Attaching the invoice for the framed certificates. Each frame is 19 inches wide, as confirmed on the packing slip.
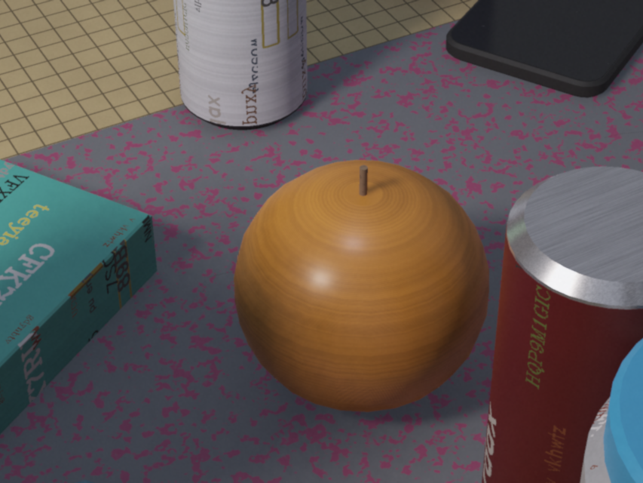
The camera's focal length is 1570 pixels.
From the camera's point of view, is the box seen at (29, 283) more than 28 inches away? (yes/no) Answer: no
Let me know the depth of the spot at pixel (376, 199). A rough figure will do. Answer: about 19 inches
